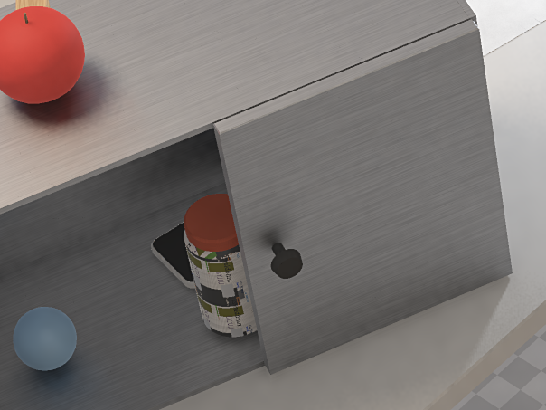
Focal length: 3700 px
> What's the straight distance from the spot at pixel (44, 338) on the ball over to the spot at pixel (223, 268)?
0.6 ft.
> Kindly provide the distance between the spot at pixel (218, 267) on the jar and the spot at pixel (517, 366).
2.9 ft.
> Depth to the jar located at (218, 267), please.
10.6 ft.
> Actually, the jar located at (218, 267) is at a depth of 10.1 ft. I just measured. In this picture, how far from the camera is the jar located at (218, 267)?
10.1 ft.
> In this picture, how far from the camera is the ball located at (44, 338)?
10.2 ft.
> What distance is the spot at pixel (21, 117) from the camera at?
9.7 ft.
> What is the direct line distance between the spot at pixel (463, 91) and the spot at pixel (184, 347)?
1.2 ft.
